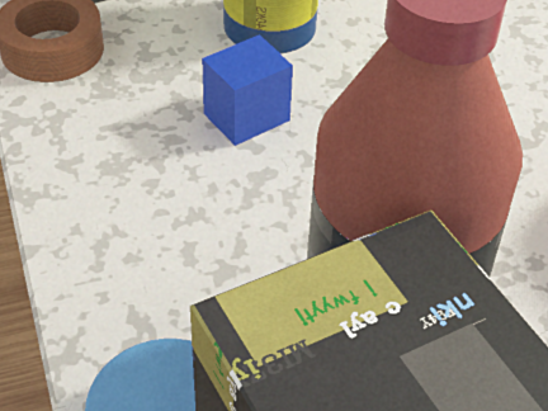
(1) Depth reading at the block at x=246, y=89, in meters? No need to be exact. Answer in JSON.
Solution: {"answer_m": 0.45}
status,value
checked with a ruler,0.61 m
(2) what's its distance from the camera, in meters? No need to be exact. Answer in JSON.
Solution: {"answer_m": 0.61}
